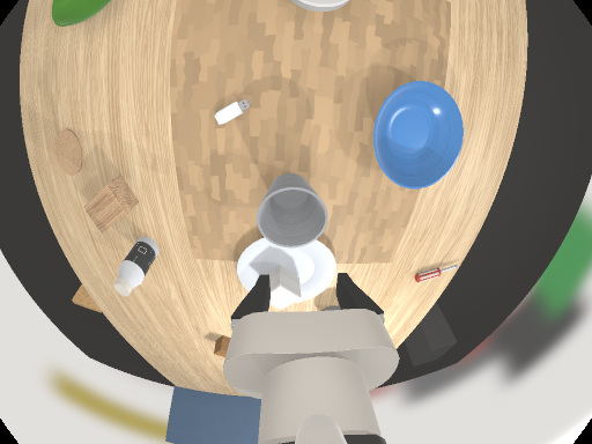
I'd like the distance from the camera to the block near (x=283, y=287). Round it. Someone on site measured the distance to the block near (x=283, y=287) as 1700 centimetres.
It looks closer to 34 centimetres, so I'd double-check that 1700 centimetres.
